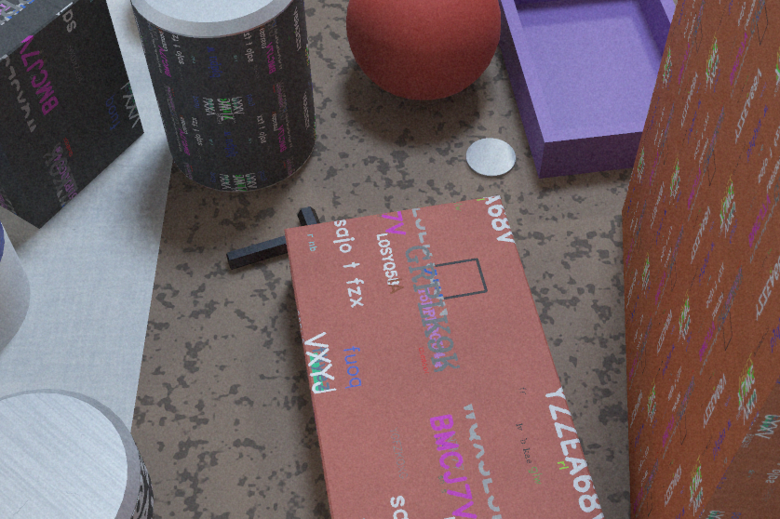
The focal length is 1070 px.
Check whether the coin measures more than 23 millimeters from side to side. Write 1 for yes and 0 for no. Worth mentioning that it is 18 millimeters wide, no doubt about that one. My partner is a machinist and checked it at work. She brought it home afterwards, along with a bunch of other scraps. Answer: 0
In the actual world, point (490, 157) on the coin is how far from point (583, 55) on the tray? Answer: 66 millimeters
